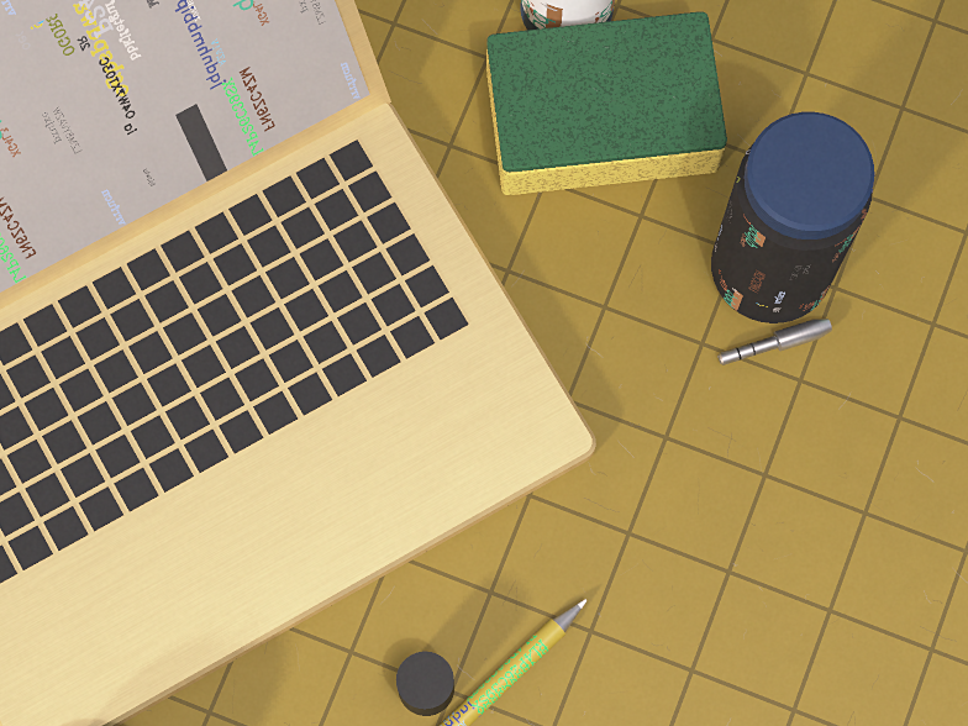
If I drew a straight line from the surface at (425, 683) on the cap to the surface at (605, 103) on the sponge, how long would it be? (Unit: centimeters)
30 cm.
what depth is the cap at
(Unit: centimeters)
98 cm.
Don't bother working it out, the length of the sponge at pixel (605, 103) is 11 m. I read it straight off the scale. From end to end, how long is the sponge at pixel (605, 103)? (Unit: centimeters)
It looks closer to 11 cm, so I'd double-check that 11 m.
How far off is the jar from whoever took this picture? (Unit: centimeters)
92 cm.
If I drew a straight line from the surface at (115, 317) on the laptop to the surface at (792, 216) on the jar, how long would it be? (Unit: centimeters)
33 cm.
